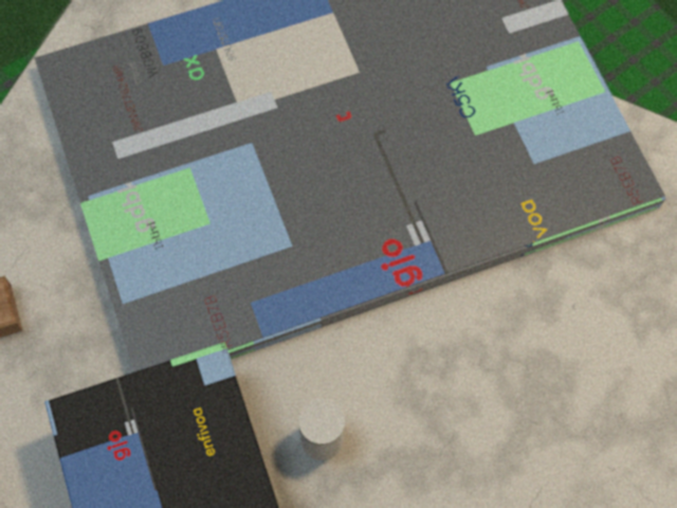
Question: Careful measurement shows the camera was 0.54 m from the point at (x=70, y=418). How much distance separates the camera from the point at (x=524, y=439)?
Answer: 0.592 m

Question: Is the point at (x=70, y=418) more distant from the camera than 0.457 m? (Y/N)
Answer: Y

